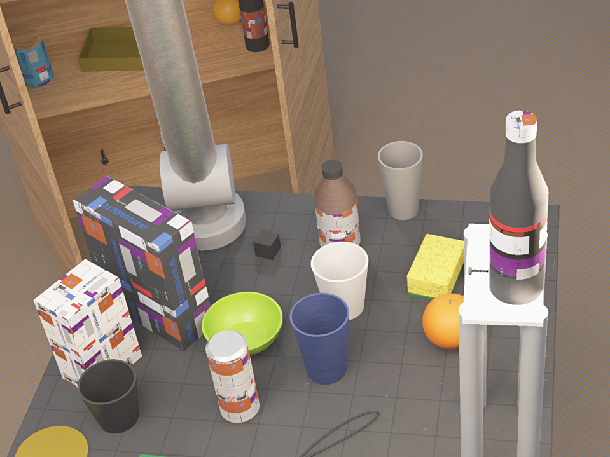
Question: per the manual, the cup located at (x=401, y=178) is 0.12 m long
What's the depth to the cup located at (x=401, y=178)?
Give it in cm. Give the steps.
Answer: Actual span ~ 12.0 cm (from the question)
Edge pixels: (400, 141), (400, 219)
Span in pixels = 219 - 141 = 78 px
Focal length ~ 1170 px
Distance = focal length * actual span / span in pixels = 1170 * 12.0 / 78 = 180.0 cm
